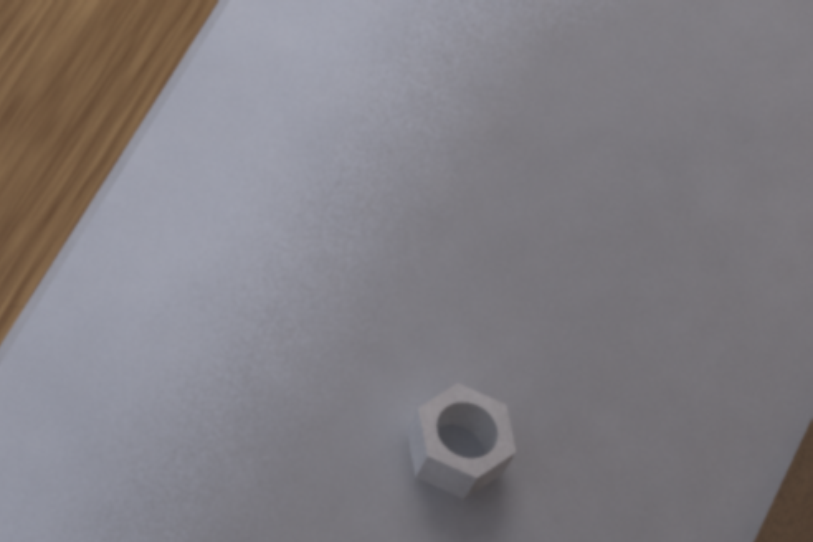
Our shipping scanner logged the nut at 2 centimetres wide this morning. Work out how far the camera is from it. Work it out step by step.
Real size ≈ 2.0 cm (your figure)
Opposite edges: (413, 419), (508, 462)
Apparent size = sqrt((508 - 413)^2 + (462 - 419)^2) = 104 px
Focal length ≈ 2980 px
Distance = focal length * real size / apparent size = 2980 * 2.0 / 104 = 57.3 cm
